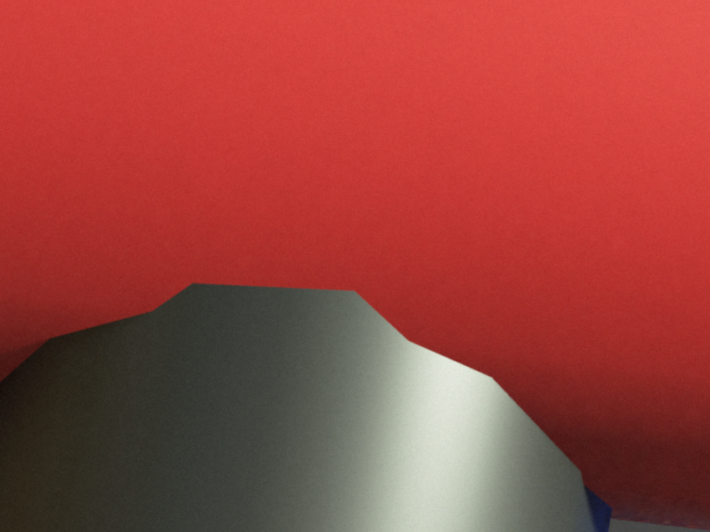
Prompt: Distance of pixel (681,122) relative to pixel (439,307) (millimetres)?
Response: 33 mm

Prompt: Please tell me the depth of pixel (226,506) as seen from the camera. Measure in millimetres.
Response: 348 mm

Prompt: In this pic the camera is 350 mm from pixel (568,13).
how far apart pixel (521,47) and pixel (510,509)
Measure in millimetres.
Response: 54 mm

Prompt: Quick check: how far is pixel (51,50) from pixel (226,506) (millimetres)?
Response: 53 mm

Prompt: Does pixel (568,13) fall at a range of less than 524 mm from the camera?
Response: yes

